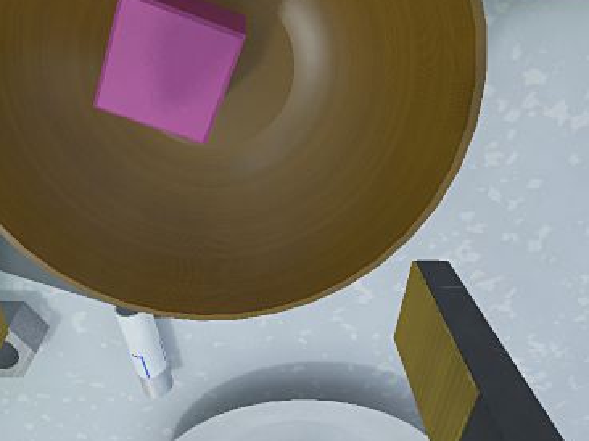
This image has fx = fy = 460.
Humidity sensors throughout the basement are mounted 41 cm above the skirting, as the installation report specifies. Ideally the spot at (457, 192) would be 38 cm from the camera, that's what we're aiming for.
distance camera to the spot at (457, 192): 23 cm
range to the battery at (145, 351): 25 cm
